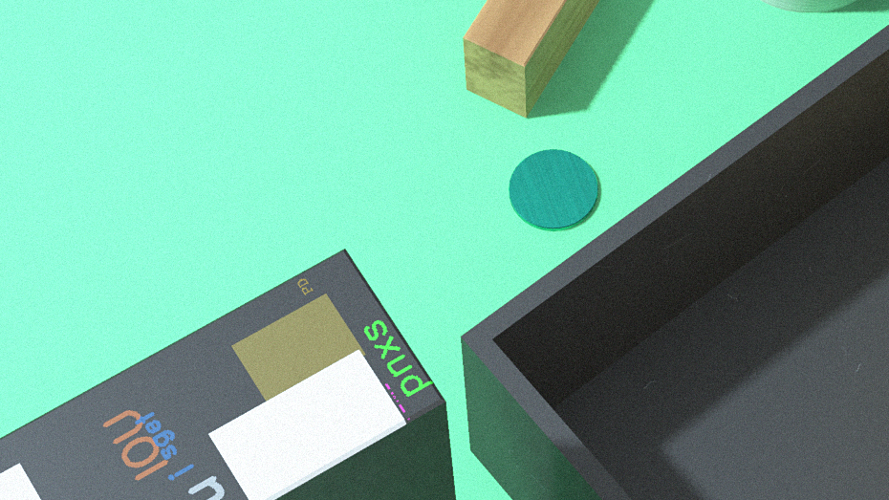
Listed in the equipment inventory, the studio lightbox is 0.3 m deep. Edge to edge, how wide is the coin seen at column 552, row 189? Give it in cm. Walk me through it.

Distance ≈ 76.8 cm
Edge pixels: (509, 190), (597, 190)
Span in the image = 597 - 509 = 88 px
Focal length ≈ 2740 px
Physical span = distance × span in the image / focal length = 76.8 × 88 / 2740 = 2.5 cm
